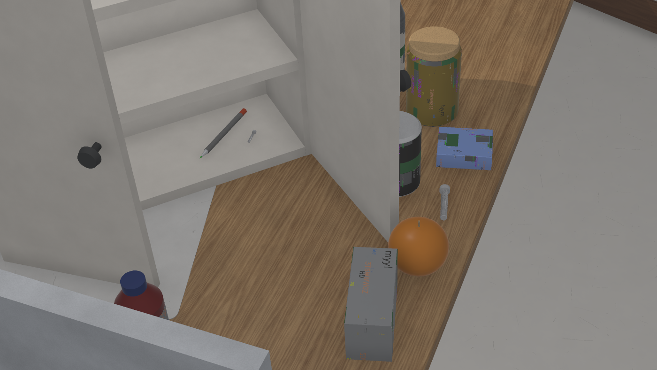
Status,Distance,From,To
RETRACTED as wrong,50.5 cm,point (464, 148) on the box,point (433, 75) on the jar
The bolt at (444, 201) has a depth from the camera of 135.7 cm.
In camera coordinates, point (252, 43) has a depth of 138 cm.
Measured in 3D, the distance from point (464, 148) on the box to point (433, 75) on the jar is 12.1 cm.
